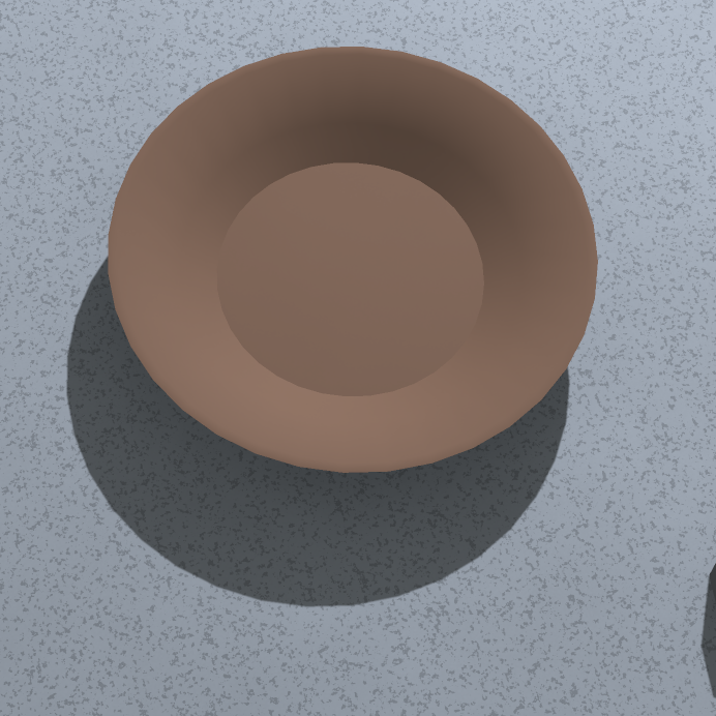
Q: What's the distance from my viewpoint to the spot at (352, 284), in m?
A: Around 0.64 m.
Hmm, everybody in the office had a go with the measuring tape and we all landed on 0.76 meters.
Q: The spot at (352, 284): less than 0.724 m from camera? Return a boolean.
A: False
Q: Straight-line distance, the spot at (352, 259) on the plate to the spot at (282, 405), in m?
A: Straight line: 0.067 m.
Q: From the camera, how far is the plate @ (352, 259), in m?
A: Depth: 0.765 m.
